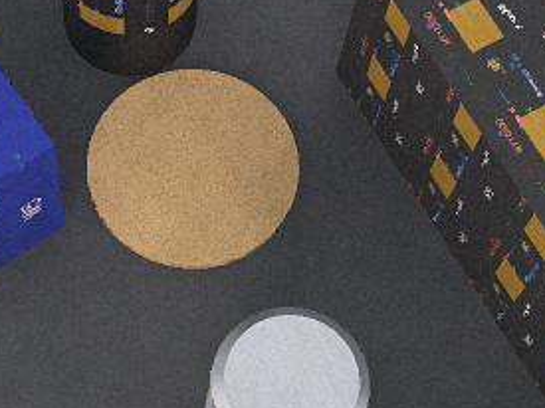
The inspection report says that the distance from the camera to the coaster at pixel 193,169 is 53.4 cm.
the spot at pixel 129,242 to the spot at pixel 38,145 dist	7.1 cm
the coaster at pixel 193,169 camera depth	53.4 cm
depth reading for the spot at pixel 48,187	48.7 cm
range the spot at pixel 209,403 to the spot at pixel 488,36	14.1 cm
